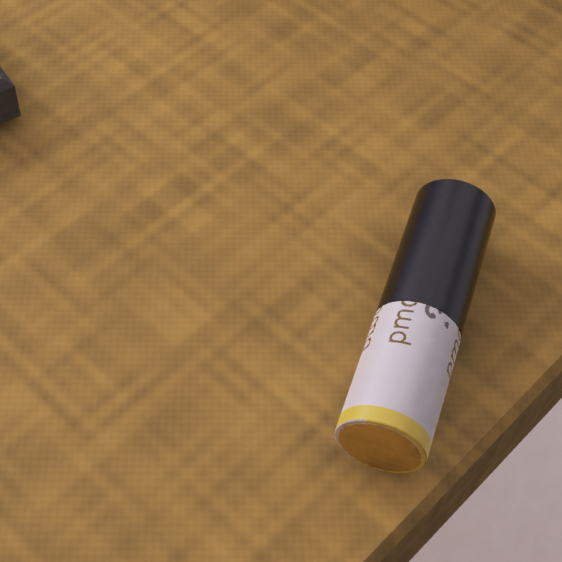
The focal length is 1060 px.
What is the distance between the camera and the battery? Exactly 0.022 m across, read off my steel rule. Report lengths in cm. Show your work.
Physical span = 2.2 cm (your figure)
Edge pixels: (376, 310), (460, 338)
Span in pixels = √((460 - 376)² + (338 - 310)²) = 89 px
Depth = focal length × physical span / span in pixels = 1060 × 2.2 / 89 = 26.2 cm
